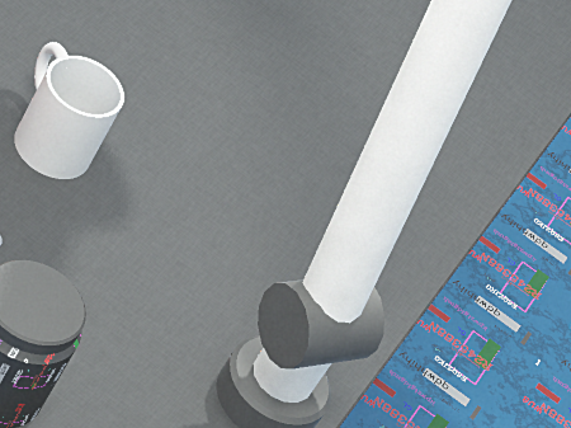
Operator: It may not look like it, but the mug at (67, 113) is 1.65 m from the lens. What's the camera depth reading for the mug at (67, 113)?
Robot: It's 1.65 m, as stated.
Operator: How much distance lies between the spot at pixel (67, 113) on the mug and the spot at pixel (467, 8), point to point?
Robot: I get 0.33 m.
